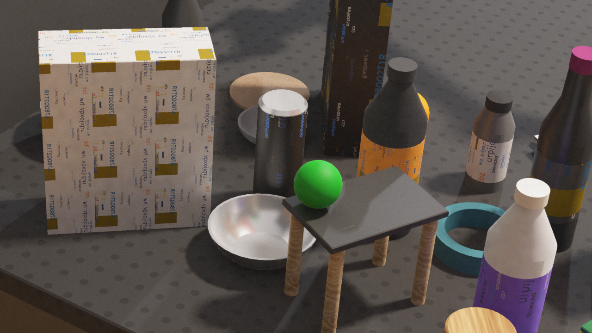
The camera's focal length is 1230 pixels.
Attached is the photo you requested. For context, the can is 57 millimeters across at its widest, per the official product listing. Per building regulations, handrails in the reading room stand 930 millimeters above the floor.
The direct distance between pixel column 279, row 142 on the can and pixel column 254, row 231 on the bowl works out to 111 millimeters.
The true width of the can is 57 millimeters.
